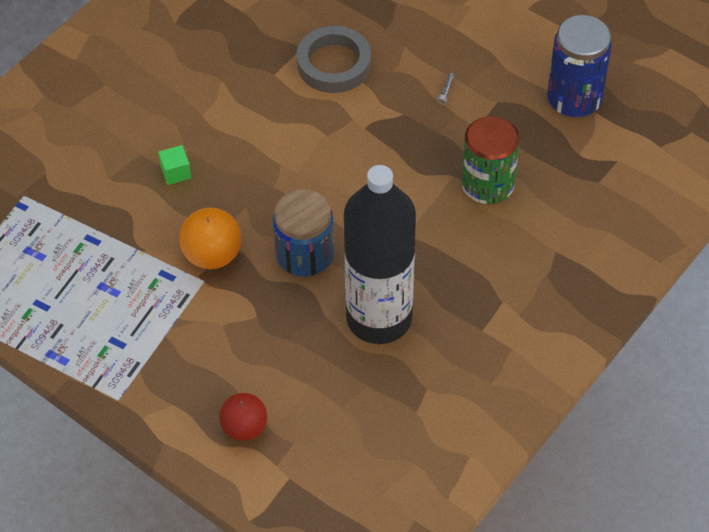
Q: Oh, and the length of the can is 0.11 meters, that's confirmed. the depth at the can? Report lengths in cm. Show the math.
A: Actual size ≈ 11.0 cm (your figure)
Edges: (484, 203), (494, 116)
Size in the image = √((494 − 484)² + (203 − 116)²) = 88 px
Focal length ≈ 1730 px
Depth = focal length × actual size ÷ size in the image = 1730 × 11.0 ÷ 88 = 216.2 cm
